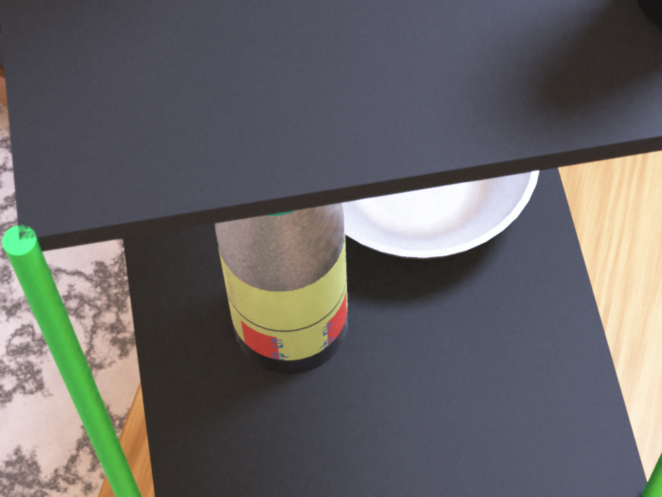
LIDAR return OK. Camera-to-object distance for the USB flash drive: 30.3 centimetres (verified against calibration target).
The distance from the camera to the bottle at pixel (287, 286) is 60 centimetres.
